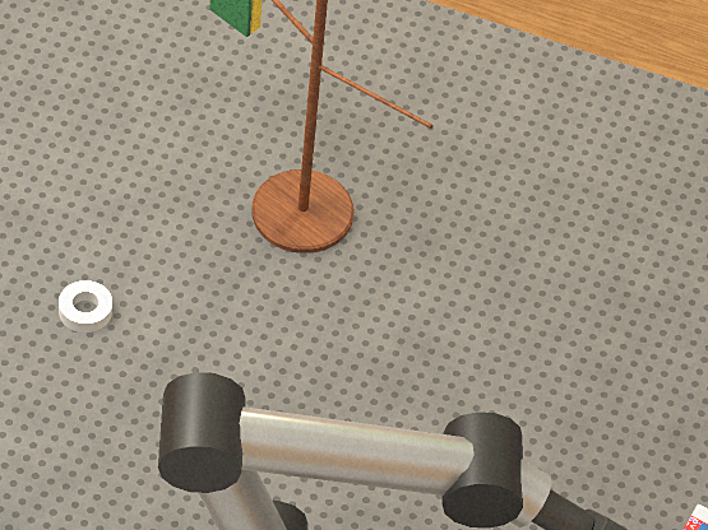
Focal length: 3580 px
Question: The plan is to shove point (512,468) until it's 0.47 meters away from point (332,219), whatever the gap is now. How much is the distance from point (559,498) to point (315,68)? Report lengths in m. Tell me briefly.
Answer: They're about 0.64 meters apart.

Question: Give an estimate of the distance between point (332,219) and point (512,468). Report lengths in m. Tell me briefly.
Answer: Somewhere around 0.65 meters.

